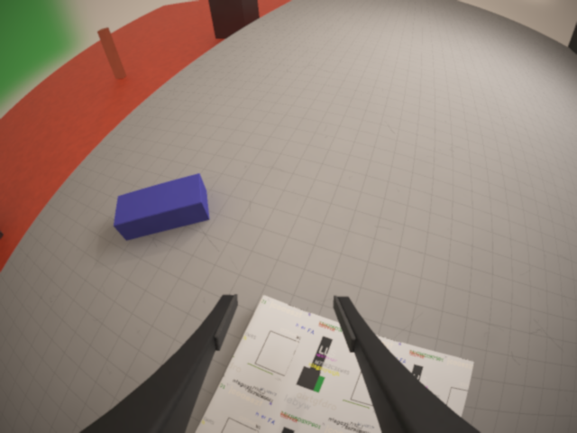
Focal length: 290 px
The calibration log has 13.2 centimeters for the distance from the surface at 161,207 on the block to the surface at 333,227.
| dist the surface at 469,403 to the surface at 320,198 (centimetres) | 19.2 |
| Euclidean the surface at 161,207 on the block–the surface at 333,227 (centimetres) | 13.2 |
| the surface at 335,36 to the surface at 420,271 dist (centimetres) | 45.3 |
